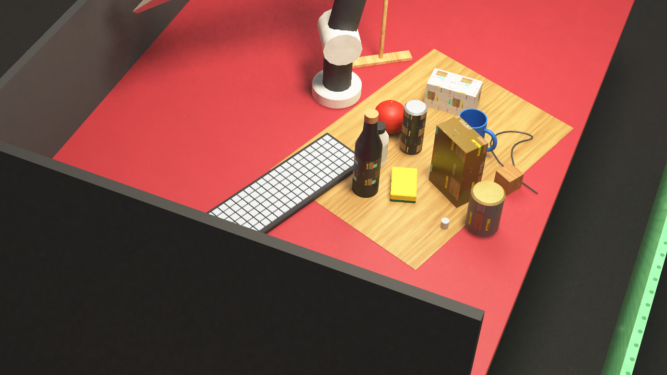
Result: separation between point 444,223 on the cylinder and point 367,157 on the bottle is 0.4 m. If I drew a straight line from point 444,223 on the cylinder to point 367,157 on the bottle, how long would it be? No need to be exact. 0.4 m.
